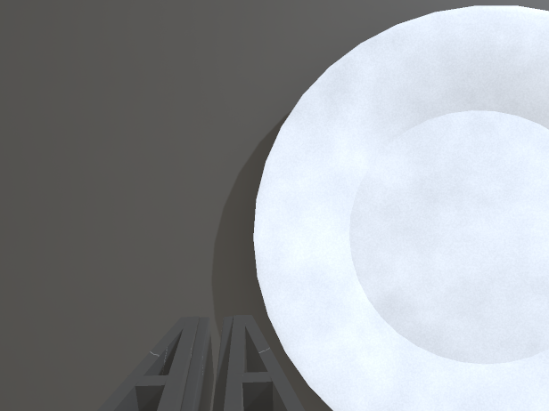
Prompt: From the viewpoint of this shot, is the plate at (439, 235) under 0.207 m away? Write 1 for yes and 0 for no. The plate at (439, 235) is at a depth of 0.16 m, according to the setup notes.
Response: 1

